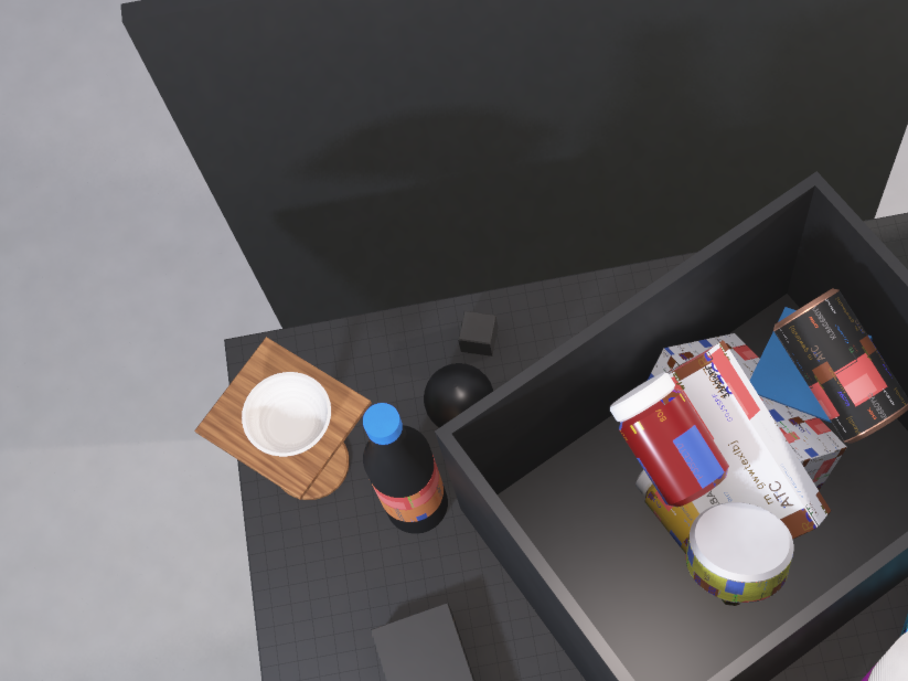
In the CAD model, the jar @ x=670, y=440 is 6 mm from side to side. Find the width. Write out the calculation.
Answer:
6 mm can't be right, so I'll go by the picture.
Distance from the camera ≈ 118.6 cm
Edge pixels: (639, 460), (701, 421)
Apparent size = √((701 - 639)² + (460 - 421)²) = 73 px
Focal length ≈ 1450 px
True size = distance from the camera × apparent size / focal length = 118.6 × 73 / 1450 = 6.0 cm
